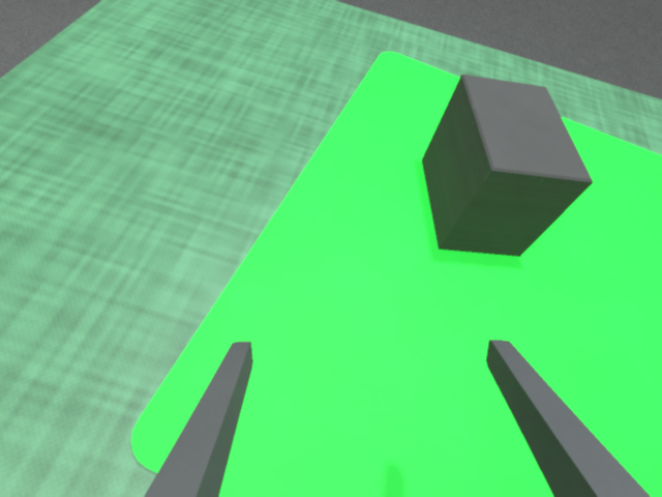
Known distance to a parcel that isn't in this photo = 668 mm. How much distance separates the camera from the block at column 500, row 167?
Somewhere near 180 mm.
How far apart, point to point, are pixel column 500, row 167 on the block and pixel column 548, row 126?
Just about 47 mm.
